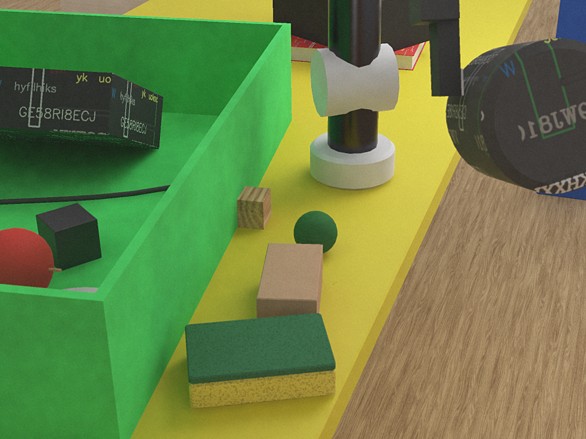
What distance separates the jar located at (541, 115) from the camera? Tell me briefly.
53 centimeters, roughly.

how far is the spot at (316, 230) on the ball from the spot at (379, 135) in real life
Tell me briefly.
Around 22 centimeters.

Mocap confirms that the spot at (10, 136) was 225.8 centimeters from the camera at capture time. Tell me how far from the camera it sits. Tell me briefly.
Depth: 225.8 centimeters.

